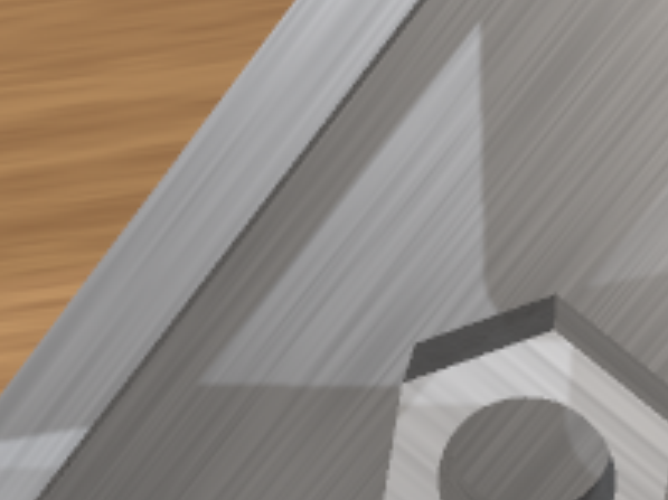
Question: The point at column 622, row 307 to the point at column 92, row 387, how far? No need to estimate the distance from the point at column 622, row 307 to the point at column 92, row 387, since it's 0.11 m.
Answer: 0.11 m

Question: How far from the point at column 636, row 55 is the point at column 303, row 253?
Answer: 0.064 m

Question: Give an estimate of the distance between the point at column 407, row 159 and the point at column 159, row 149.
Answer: 0.042 m

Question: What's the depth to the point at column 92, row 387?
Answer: 0.223 m

